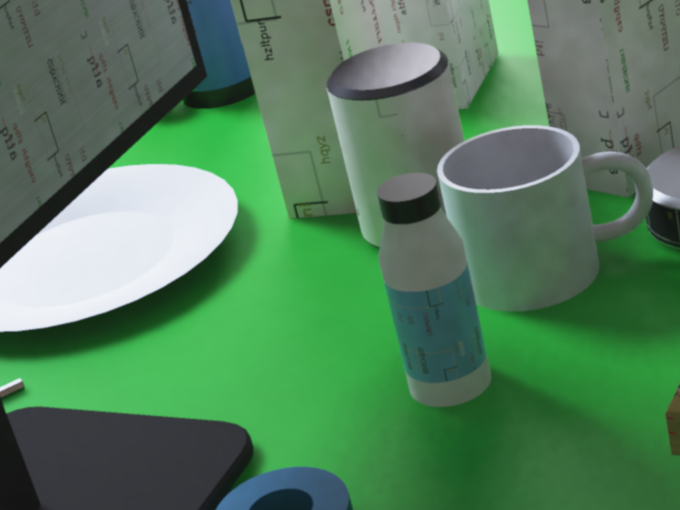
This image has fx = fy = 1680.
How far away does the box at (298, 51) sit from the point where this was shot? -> Roughly 103.4 cm
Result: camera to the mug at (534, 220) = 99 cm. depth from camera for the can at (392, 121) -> Roughly 106.4 cm
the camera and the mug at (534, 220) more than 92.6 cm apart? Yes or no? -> Yes
